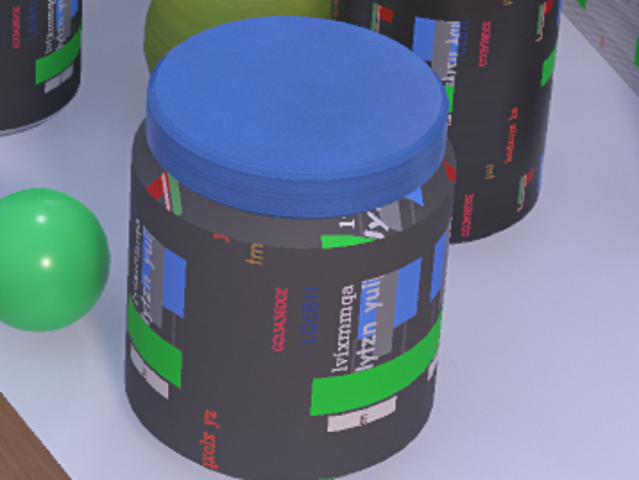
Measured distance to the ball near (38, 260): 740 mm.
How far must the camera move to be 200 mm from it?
540 mm.
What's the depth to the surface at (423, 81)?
Approx. 703 mm.
